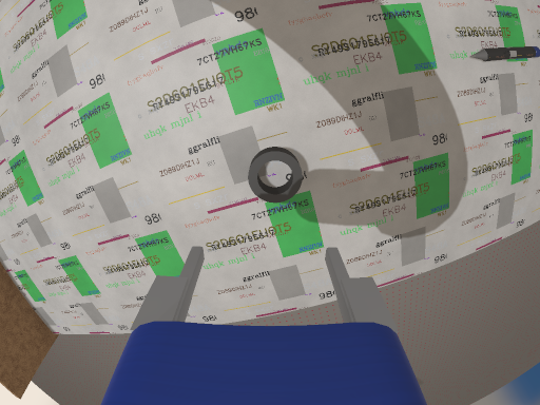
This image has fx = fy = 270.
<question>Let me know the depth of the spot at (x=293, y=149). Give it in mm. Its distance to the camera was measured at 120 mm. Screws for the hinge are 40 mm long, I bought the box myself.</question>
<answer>120 mm</answer>
